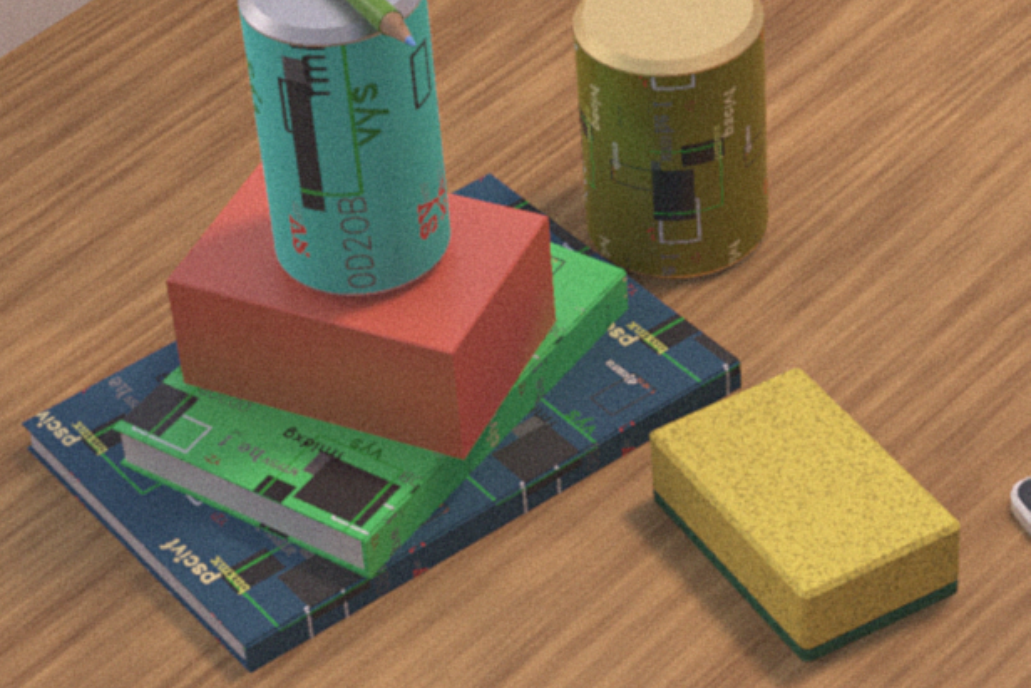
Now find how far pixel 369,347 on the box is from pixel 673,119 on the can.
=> 16.5 centimeters
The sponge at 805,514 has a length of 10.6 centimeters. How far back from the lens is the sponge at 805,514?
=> 114 centimeters
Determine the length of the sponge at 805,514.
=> 10.6 centimeters
